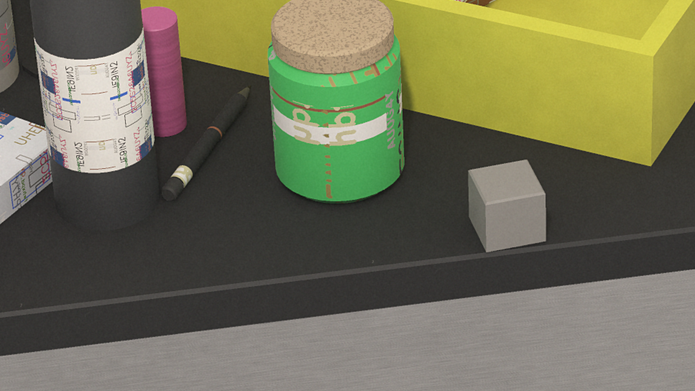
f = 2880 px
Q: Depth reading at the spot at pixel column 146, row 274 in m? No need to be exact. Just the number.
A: 1.6
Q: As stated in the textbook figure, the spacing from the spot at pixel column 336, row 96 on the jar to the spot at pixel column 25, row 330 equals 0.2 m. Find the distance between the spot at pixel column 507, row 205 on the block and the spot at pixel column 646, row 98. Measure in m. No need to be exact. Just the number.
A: 0.1
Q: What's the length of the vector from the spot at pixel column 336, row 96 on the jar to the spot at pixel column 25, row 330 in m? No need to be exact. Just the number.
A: 0.2
